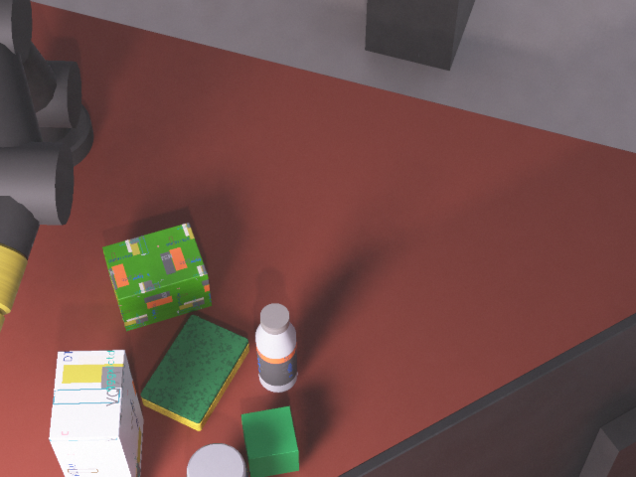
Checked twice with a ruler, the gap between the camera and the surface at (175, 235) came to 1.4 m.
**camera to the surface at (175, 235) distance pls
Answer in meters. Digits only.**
1.4

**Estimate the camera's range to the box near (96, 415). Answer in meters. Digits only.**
1.18

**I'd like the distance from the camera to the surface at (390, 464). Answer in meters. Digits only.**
0.84

